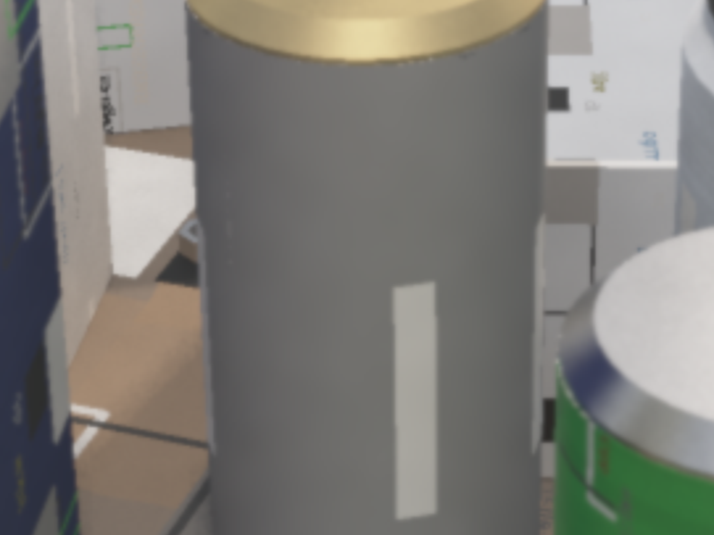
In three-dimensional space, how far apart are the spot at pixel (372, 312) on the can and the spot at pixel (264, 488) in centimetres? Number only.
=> 3.9
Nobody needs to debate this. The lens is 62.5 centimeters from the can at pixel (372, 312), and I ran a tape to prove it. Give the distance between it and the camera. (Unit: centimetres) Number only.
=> 62.5
